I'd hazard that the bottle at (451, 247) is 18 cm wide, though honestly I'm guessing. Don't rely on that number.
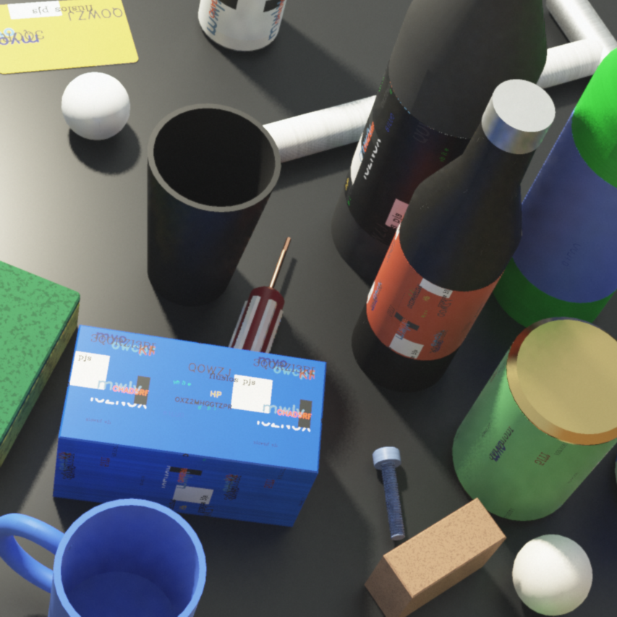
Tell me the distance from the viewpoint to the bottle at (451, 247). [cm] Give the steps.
Real size ≈ 5.8 cm
Edges: (406, 209), (509, 260)
Apparent size = √((509 − 406)² + (260 − 209)²) = 115 px
Focal length ≈ 1400 px
Distance = focal length × real size ÷ apparent size = 1400 × 5.8 ÷ 115 = 70.6 cm
